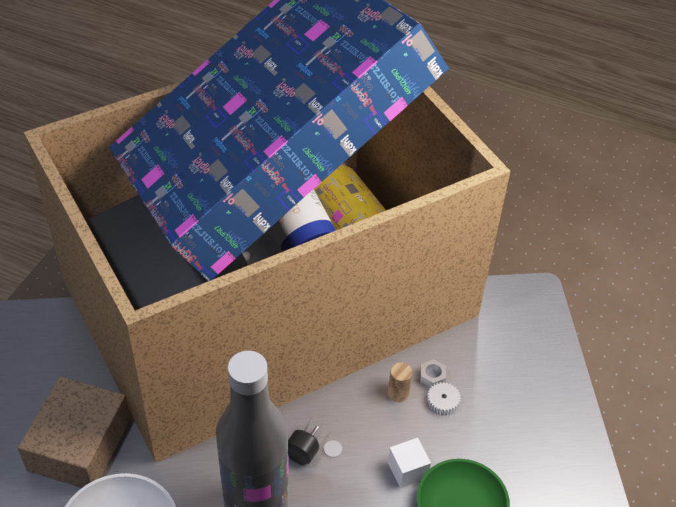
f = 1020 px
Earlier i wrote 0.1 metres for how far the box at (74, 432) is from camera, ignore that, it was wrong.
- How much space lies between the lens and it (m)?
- 0.956 metres.
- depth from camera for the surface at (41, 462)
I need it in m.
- 0.952 metres.
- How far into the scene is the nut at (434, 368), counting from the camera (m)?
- 1.062 metres.
